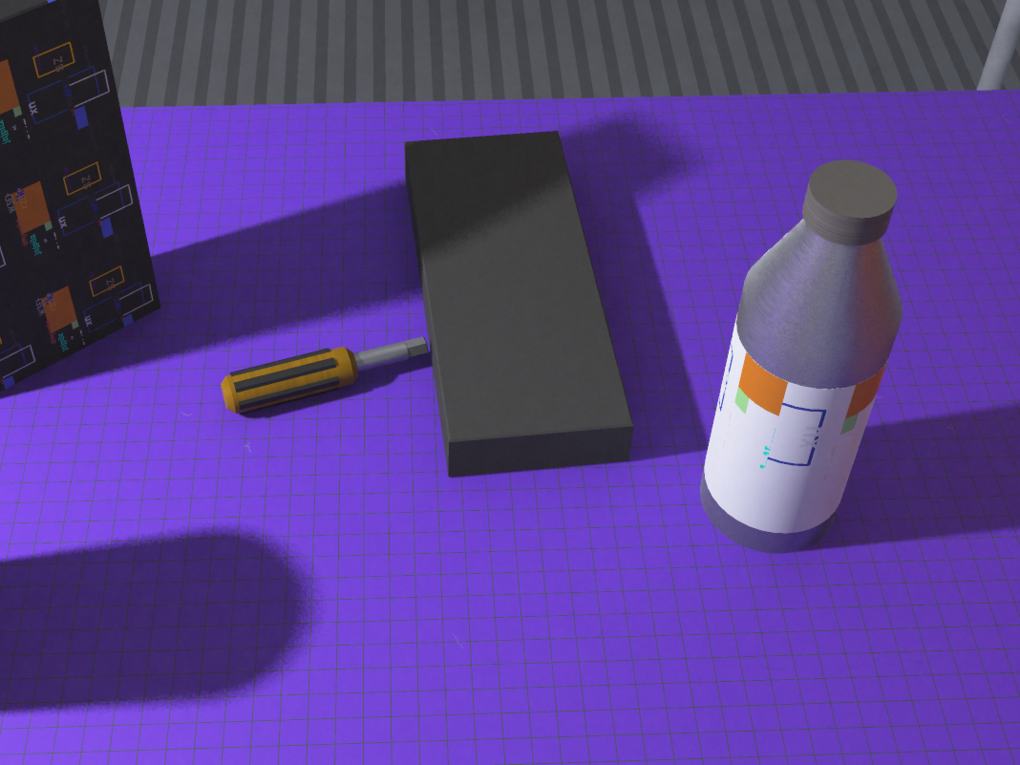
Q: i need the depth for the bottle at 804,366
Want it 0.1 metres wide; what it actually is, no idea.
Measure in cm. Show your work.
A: Physical span ~ 5.7 cm
Edge pixels: (734, 331), (880, 380)
Span in pixels = sqrt((880 - 734)**2 + (380 - 331)**2) = 154 px
Focal length ~ 1470 px
Depth = focal length * physical span / span in pixels = 1470 * 5.7 / 154 = 54.4 cm
